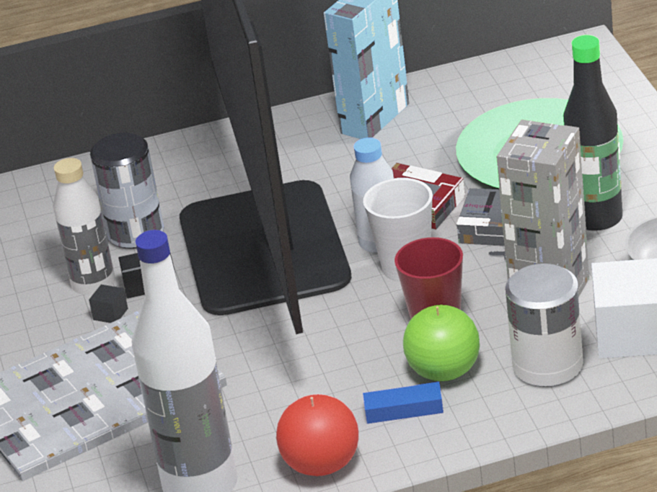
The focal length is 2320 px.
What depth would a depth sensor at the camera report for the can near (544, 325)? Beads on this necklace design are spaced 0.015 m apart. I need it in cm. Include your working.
Physical size ~ 12.8 cm
Opposite edges: (539, 263), (548, 386)
Size in pixels = sqrt((548 - 539)**2 + (386 - 263)**2) = 123 px
Depth = focal length * physical size / size in pixels = 2320 * 12.8 / 123 = 241.4 cm
